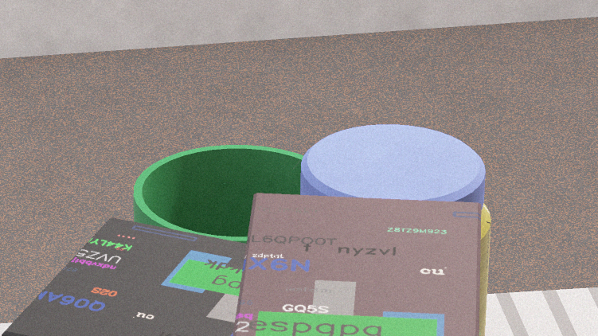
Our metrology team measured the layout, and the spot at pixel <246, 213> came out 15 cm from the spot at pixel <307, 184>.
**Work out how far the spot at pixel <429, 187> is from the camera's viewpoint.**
108.1 cm

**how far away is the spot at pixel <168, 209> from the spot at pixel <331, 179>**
15 cm

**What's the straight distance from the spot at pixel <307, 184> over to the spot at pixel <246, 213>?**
15 cm

